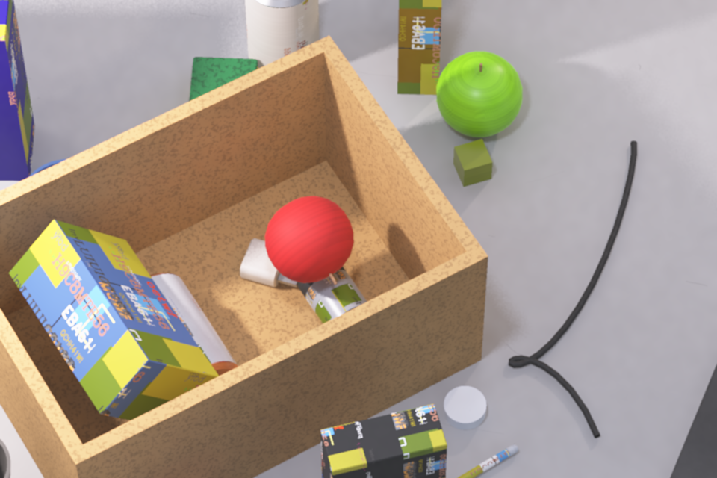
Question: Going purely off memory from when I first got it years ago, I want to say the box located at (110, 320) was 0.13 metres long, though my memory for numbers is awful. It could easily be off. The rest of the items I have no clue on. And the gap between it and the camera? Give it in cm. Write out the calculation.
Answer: Real span ≈ 17.9 cm
Opposite edges: (46, 229), (165, 402)
Apparent span = sqrt((165 - 46)^2 + (402 - 229)^2) = 210 px
Focal length ≈ 2920 px
Depth = focal length * real span / apparent span = 2920 * 17.9 / 210 = 248.9 cm
